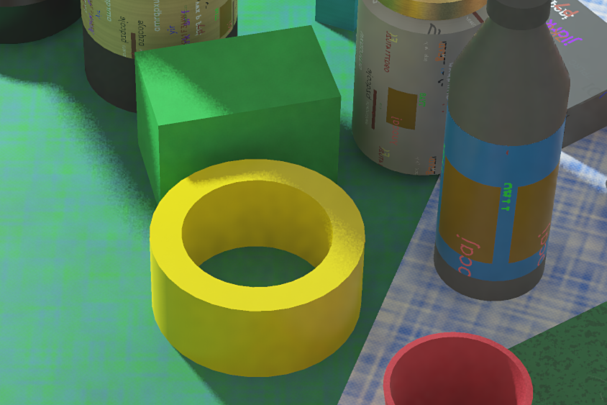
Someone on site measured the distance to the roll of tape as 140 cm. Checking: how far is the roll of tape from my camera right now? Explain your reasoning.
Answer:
Depth ≈ 140.0 cm (from the question)
There's nothing to calculate: the depth is 140.0 cm.
